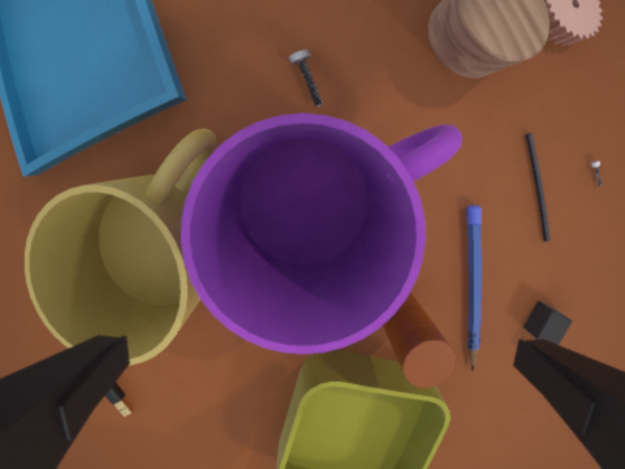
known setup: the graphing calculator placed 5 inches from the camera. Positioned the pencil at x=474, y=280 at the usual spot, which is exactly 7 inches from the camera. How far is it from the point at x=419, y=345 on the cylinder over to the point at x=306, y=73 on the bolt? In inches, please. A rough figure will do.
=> approximately 4 inches
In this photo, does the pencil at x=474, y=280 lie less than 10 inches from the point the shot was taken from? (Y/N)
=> Y
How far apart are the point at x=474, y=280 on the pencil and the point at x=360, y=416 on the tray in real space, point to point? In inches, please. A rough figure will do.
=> approximately 3 inches
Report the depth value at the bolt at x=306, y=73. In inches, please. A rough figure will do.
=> approximately 6 inches
